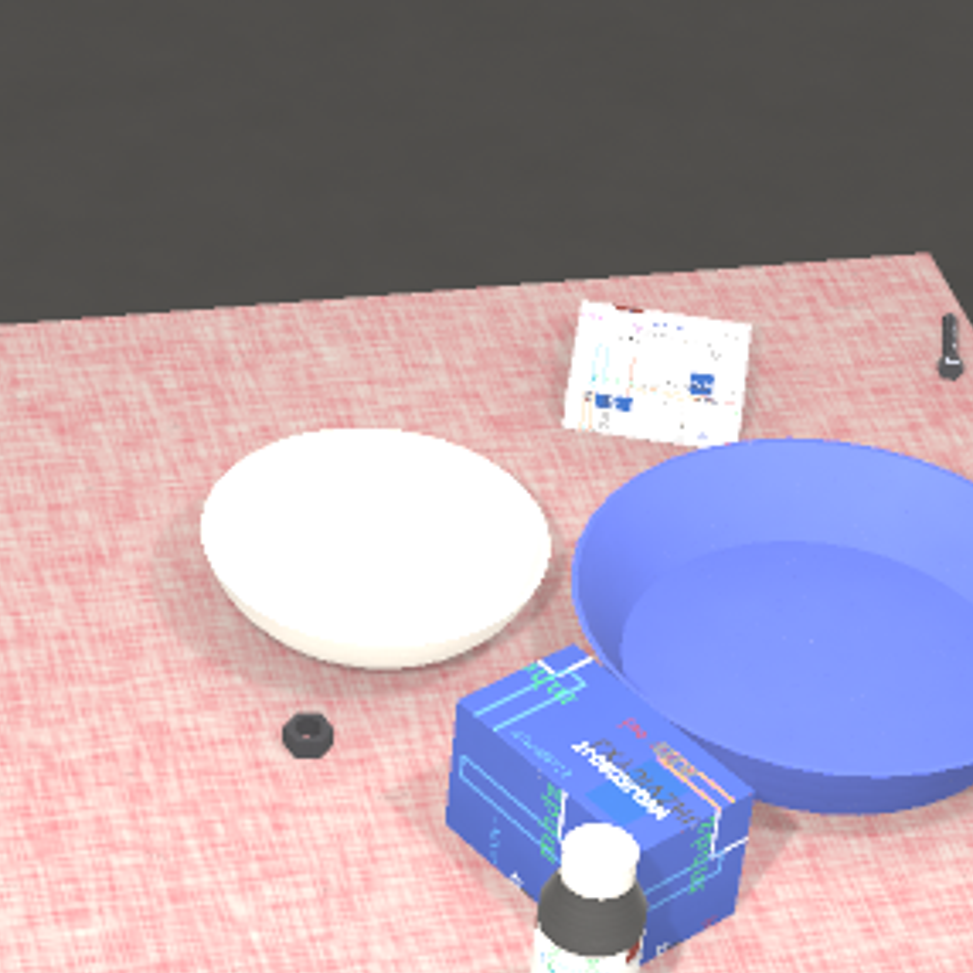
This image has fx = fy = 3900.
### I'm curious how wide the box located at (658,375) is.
Roughly 0.08 m

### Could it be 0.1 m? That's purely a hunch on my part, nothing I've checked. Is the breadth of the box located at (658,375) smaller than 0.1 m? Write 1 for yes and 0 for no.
1

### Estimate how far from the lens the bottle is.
Roughly 1.56 m

